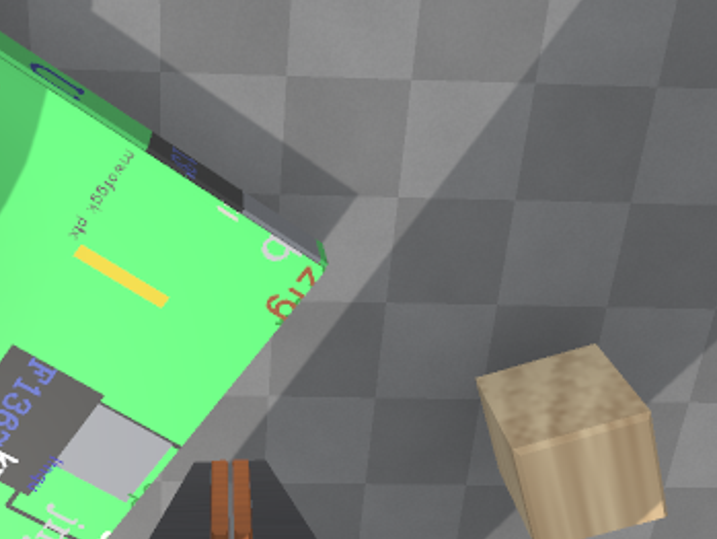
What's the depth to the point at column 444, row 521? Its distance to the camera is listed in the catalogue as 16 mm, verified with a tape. Roughly 233 mm. The 16 mm figure must have the wrong number or unit.
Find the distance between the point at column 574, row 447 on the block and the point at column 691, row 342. 51 mm or so.
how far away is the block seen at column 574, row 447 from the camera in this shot Depth: 189 mm.
